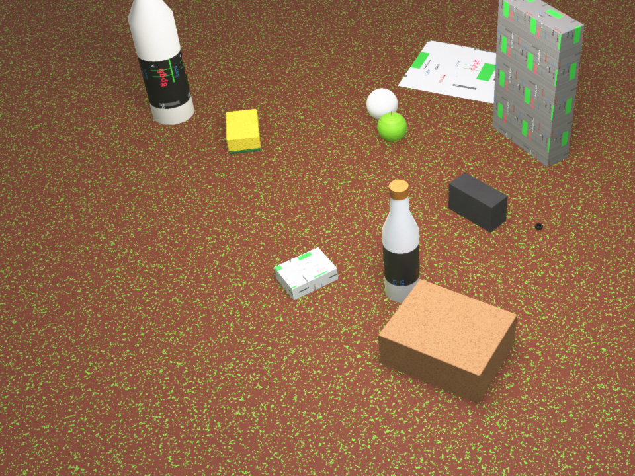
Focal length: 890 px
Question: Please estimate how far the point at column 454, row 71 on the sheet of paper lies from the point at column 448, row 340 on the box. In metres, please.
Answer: My estimate is 0.87 meters.

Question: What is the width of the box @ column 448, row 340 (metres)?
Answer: The box @ column 448, row 340: about 0.18 meters.

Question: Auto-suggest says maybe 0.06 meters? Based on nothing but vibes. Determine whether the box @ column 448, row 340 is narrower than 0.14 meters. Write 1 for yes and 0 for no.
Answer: 0

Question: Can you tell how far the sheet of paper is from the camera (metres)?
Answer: Around 2.04 meters.

